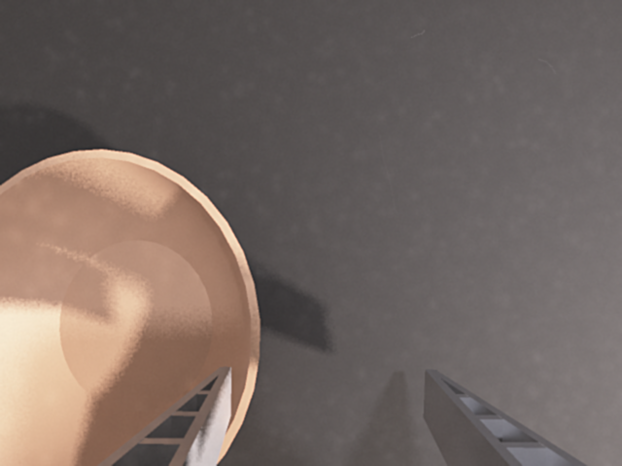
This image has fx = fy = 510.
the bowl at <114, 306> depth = 8.6 inches
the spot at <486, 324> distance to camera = 7.5 inches
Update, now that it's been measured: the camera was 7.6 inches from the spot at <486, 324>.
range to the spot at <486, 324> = 7.6 inches
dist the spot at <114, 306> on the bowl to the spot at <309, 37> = 5.6 inches
